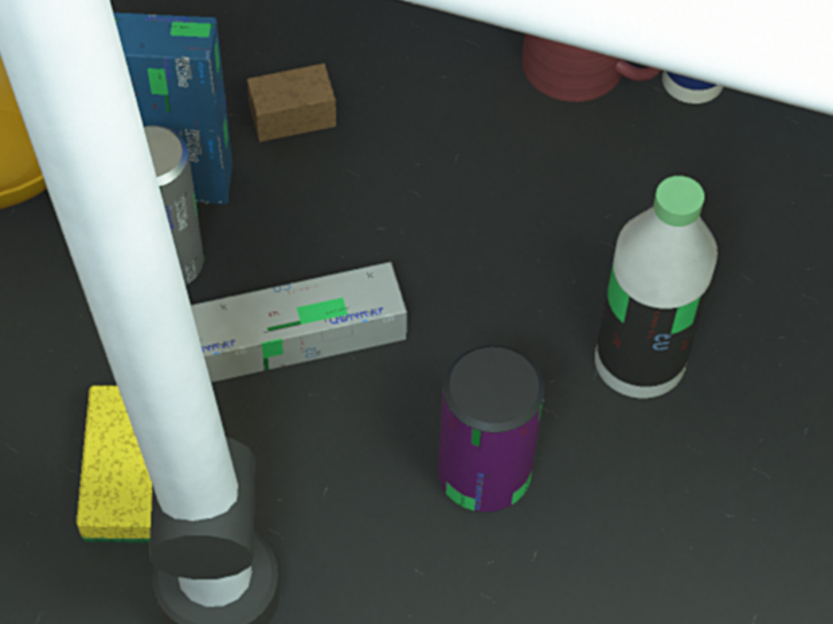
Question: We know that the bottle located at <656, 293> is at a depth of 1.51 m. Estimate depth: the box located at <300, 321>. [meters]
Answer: 1.65 m

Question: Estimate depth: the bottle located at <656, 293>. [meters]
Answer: 1.51 m

